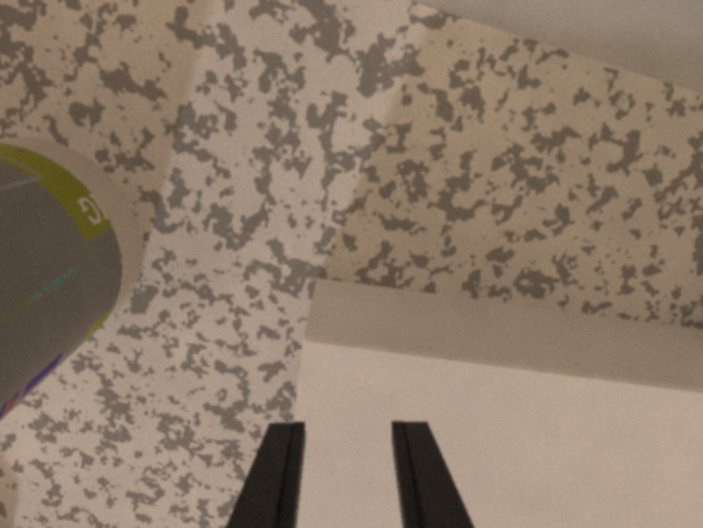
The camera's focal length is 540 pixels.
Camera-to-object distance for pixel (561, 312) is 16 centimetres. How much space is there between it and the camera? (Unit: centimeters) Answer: 16 centimeters
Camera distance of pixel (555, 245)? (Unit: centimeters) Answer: 15.6 centimeters
